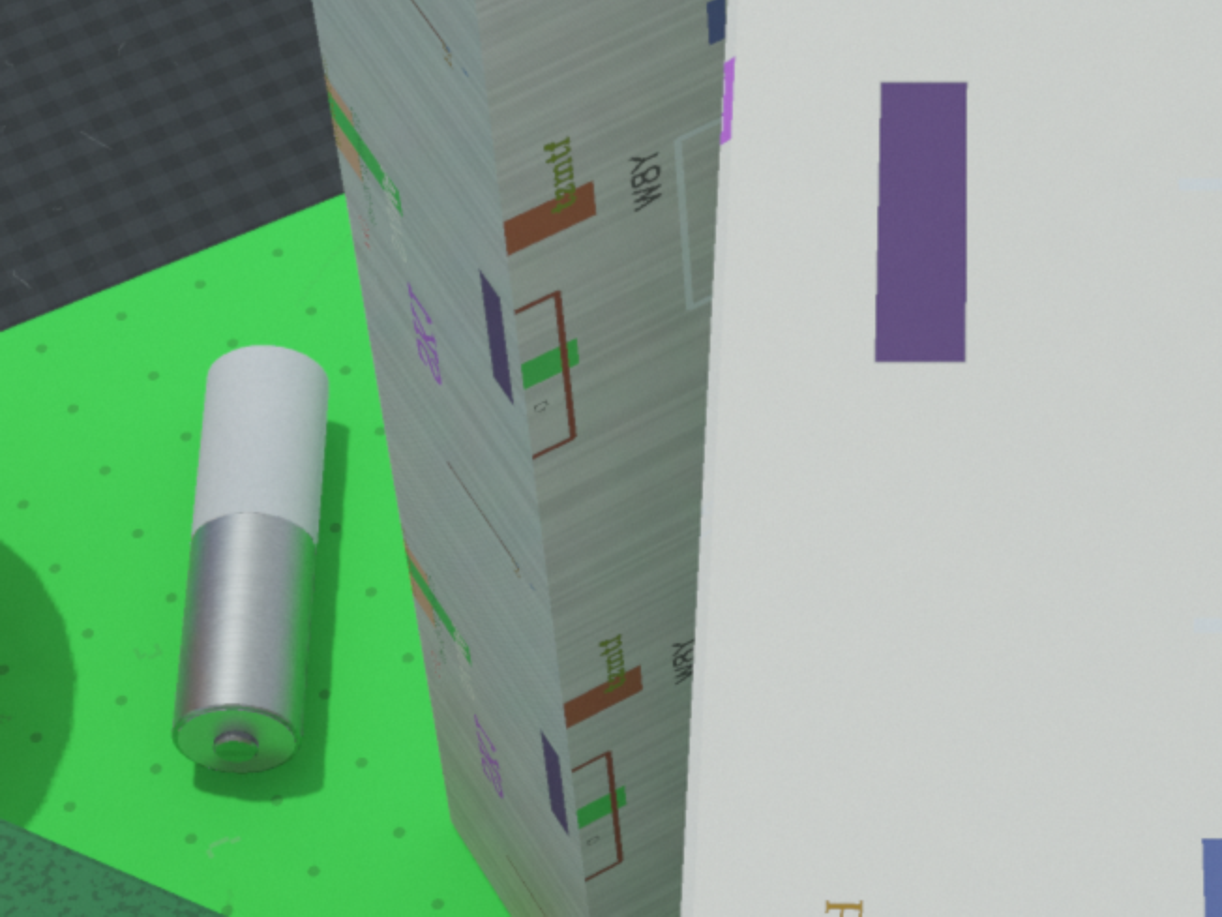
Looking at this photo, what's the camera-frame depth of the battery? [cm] The battery sits about 48.2 centimetres away.
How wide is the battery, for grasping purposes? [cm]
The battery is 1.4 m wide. I think there's been a mix-up: it looks like 1.4 centimetres, not 1.4 m.
